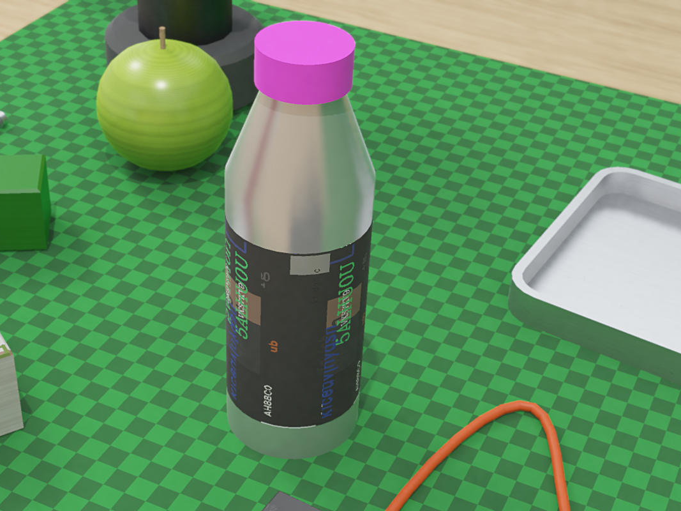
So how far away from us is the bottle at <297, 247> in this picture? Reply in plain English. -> It's roughly 37.6 cm from the lens.
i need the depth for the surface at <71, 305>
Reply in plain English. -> 49.4 cm from the camera.
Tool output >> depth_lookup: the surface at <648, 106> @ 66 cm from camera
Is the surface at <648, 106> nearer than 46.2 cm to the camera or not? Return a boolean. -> false
